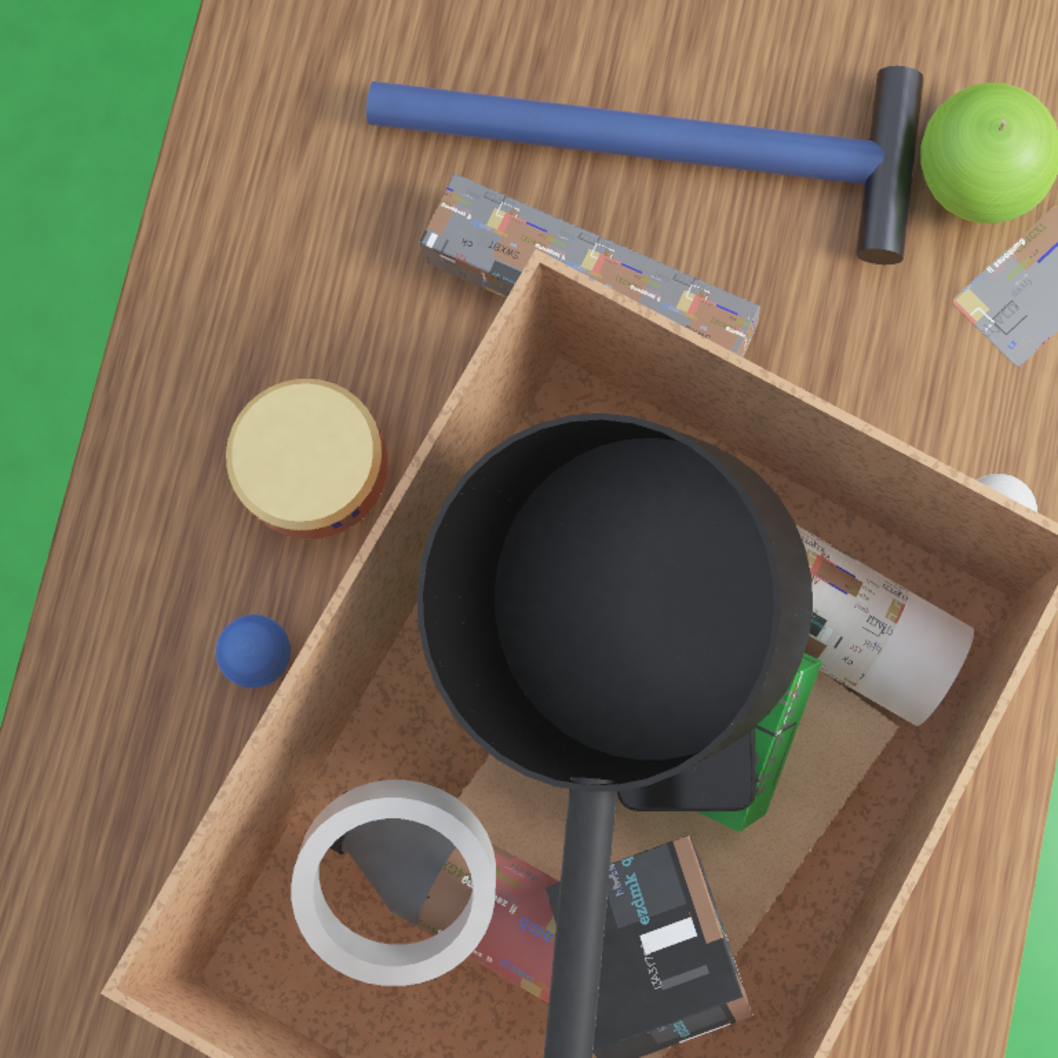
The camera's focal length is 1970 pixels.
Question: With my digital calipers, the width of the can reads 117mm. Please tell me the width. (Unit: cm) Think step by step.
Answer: Actual size ≈ 11.7 cm, as given
So the width is 11.7 cm.
